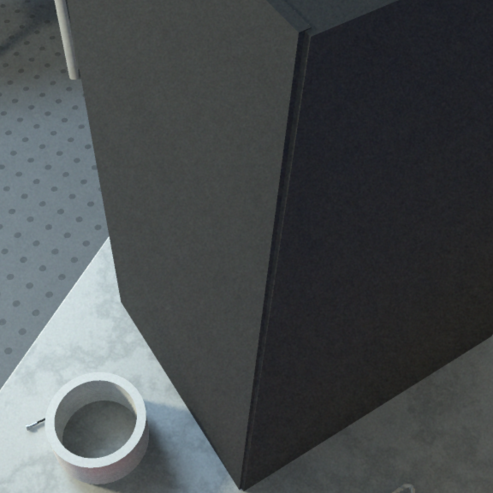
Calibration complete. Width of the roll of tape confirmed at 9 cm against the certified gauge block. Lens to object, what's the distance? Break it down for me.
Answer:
Real size = 9.0 cm, as given
Endpoints: (53, 450), (144, 405)
Size in pixels = sqrt((144 - 53)^2 + (450 - 405)^2) = 102 px
Focal length: about 750 px
Depth = focal length * real size / size in pixels = 750 * 9.0 / 102 = 66.2 cm
